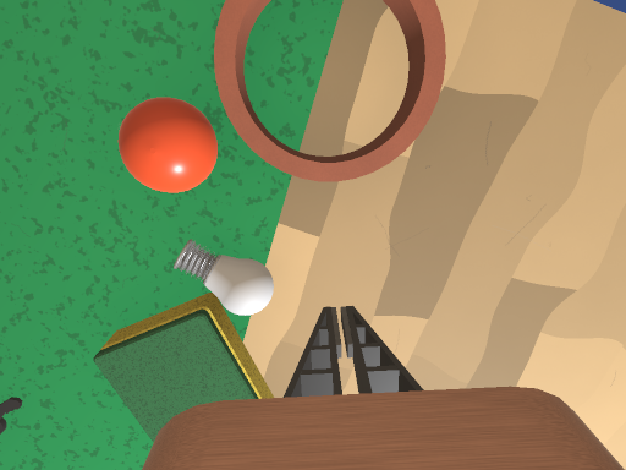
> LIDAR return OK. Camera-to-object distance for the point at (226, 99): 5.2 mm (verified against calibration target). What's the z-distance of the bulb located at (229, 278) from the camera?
Somewhere near 178 mm.
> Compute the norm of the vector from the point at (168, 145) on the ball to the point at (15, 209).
approx 106 mm
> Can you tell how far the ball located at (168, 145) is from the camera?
144 mm.
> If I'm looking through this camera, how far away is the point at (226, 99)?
About 153 mm, going by the photo. Is 5.2 mm a typo?
